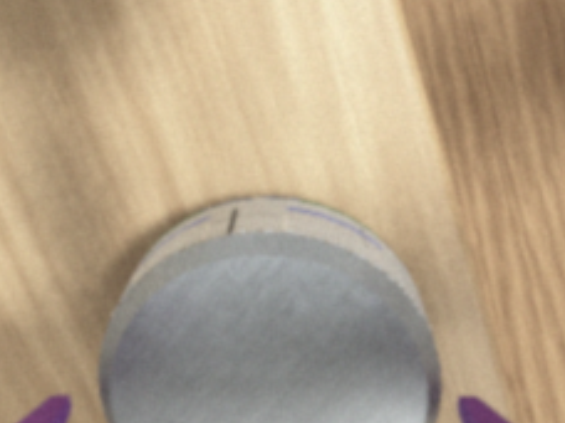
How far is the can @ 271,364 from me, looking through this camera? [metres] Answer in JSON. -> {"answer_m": 0.175}
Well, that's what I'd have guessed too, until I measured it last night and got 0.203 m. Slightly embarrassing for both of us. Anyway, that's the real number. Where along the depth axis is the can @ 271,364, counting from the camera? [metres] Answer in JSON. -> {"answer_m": 0.203}
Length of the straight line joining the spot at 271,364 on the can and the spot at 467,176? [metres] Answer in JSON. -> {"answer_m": 0.794}
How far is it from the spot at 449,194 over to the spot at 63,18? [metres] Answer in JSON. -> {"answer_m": 0.127}
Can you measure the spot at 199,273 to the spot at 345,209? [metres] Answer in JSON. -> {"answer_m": 0.057}
